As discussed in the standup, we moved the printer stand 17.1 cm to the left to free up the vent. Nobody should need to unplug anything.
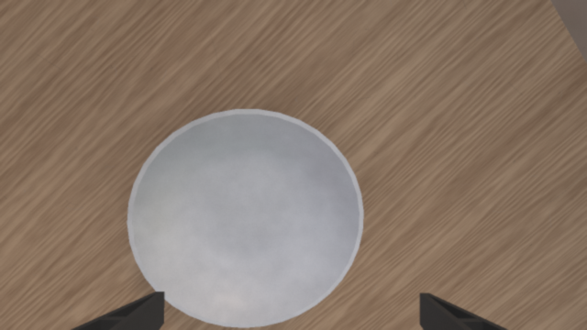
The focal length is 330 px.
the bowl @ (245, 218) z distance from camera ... 24.3 cm
